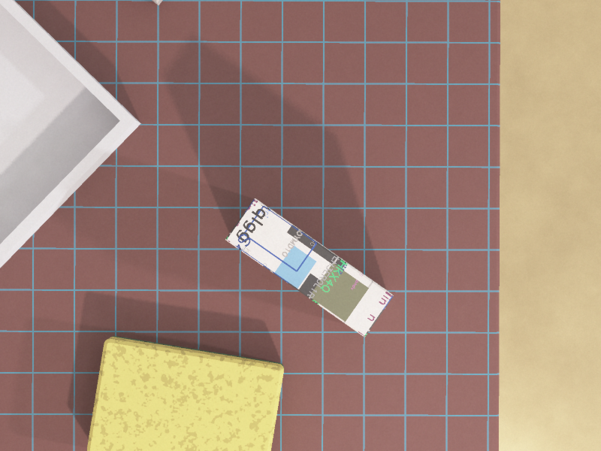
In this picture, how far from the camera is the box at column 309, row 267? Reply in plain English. The box at column 309, row 267 sits about 0.84 m away.
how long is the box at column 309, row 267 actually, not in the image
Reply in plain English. My estimate is 0.091 m.
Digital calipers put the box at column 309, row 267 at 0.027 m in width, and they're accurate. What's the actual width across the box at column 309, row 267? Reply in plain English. Based on your figure, 0.027 m.
